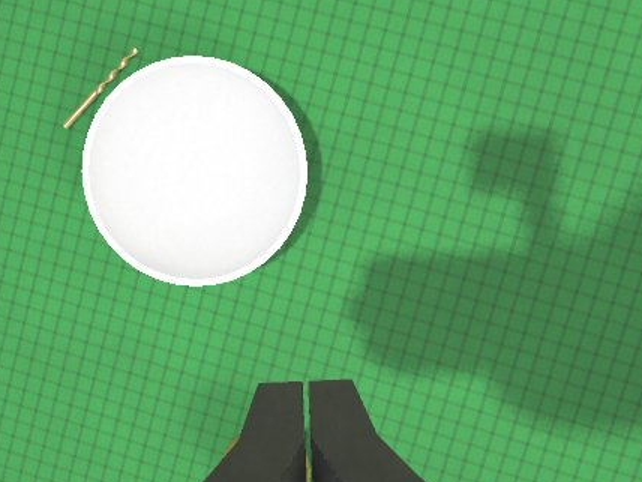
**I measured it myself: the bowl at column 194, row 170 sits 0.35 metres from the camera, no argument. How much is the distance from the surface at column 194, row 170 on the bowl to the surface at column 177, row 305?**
~0.07 metres.

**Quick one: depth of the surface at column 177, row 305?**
~0.36 metres.

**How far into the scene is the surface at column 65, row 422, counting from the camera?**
~0.38 metres.

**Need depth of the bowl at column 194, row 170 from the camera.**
0.35 metres.

